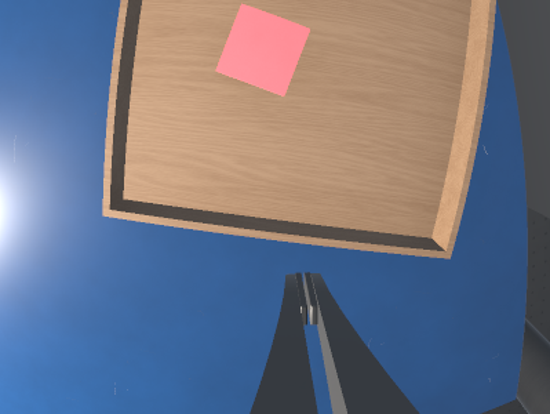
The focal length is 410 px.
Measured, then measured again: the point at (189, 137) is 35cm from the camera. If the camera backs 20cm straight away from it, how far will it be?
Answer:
55cm.
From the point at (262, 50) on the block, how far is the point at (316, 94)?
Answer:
Approximately 7.8cm.
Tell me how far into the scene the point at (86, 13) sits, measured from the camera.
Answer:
Approximately 31.8cm.
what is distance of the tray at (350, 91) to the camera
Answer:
Approximately 34.2cm.
